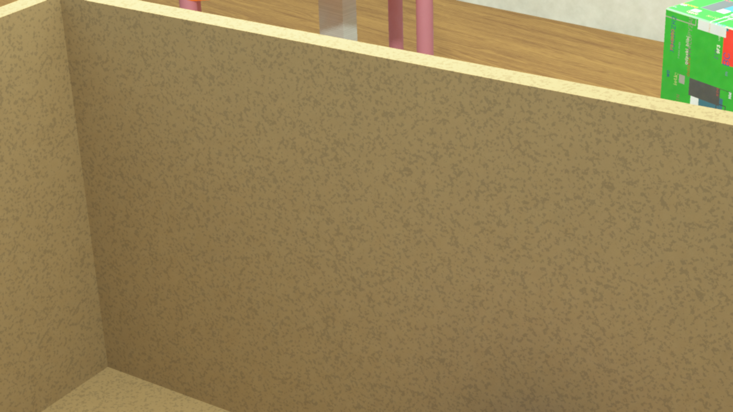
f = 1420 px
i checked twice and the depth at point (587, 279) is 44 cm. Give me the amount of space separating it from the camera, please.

44 cm

